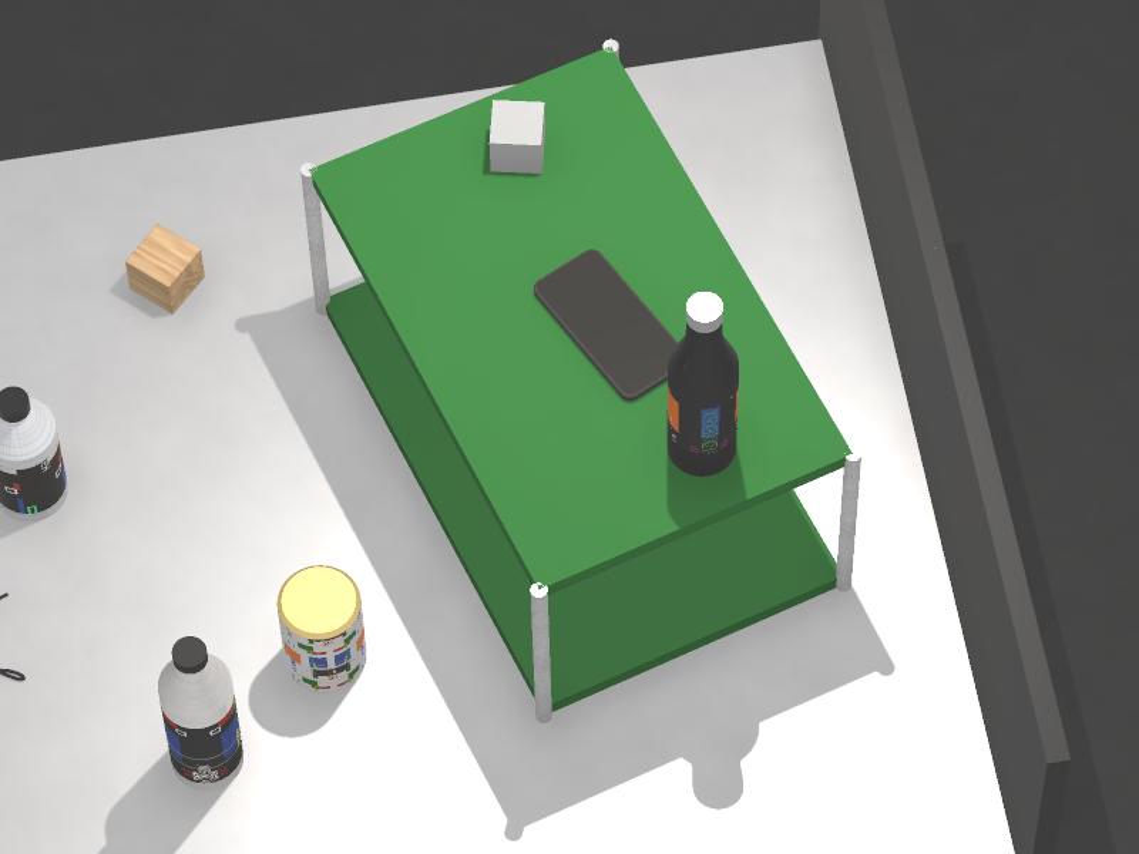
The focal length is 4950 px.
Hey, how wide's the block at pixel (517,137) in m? 0.05
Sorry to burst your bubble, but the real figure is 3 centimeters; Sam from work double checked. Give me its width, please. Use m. 0.03
